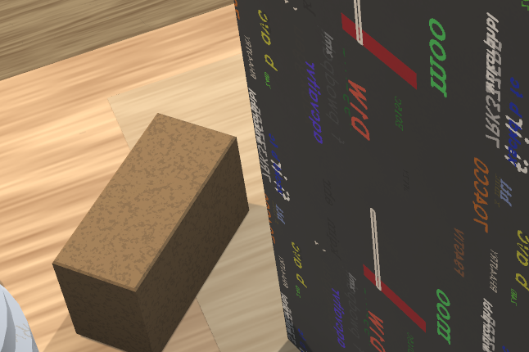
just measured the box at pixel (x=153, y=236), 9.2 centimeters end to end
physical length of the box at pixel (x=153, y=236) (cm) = 9.2
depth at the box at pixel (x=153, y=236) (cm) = 56
